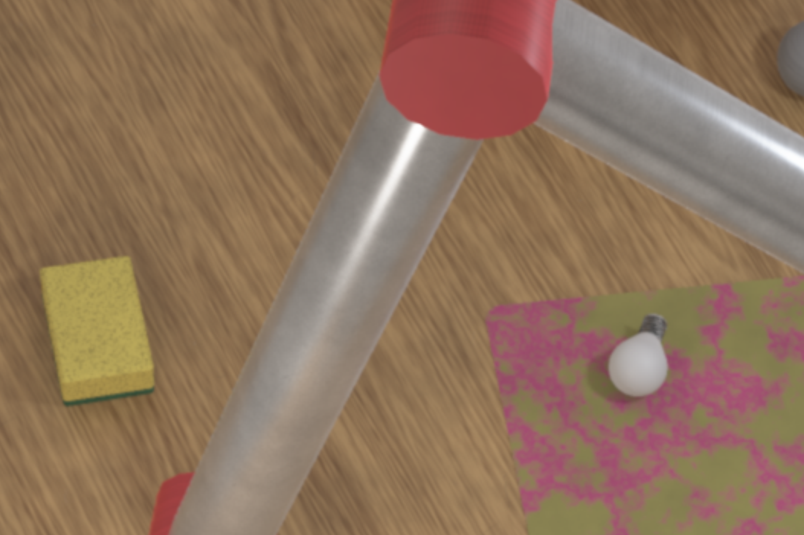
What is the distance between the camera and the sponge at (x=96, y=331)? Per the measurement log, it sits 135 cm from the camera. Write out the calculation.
Distance from the camera ≈ 135.0 cm (given)
There's nothing to calculate: the depth is 135.0 cm.
